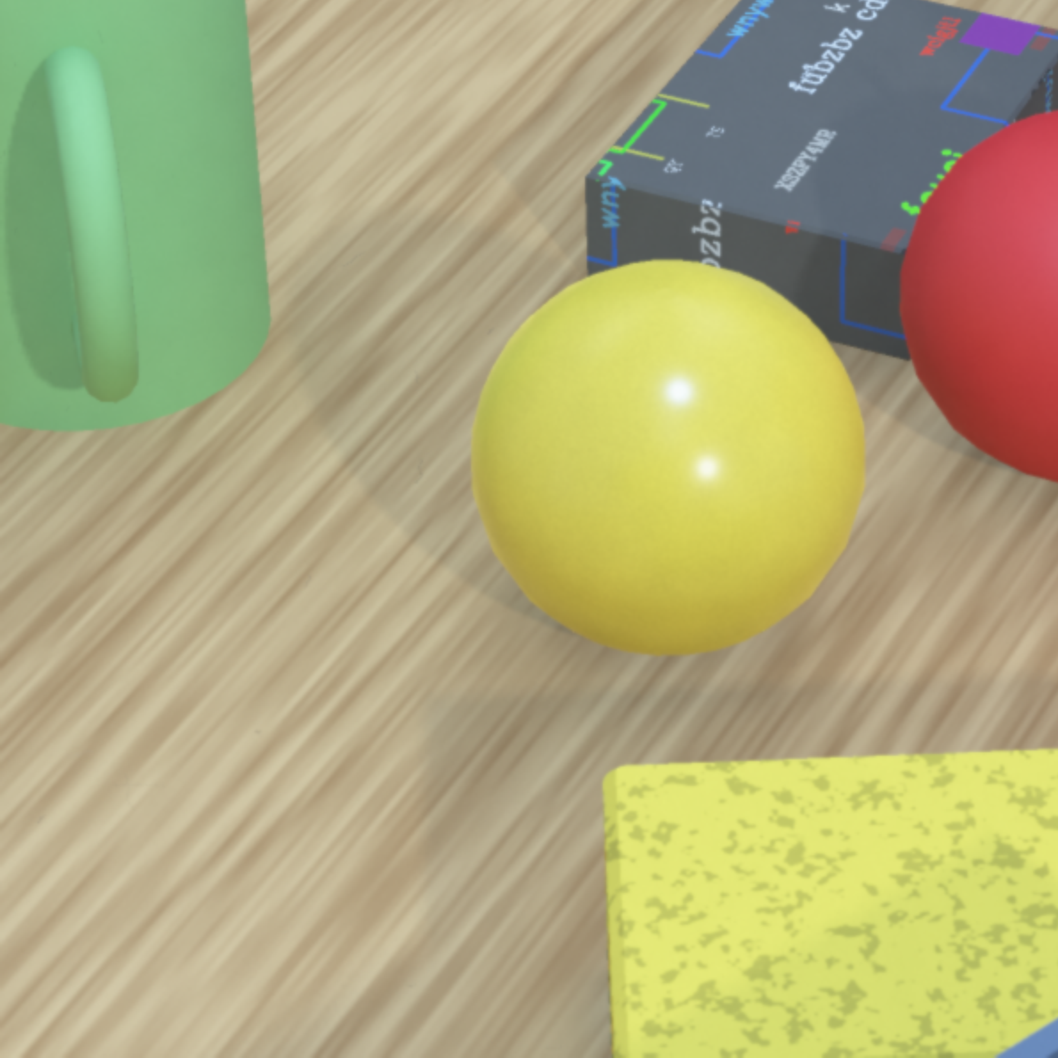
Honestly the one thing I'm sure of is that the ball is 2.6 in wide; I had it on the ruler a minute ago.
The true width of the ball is 2.6 in.
